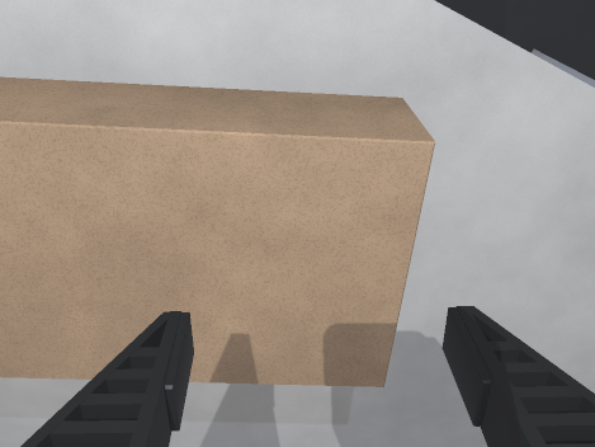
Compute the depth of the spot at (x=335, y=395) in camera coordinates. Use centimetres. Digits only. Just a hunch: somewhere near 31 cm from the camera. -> 37.7
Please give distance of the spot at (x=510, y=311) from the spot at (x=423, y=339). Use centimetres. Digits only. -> 5.6
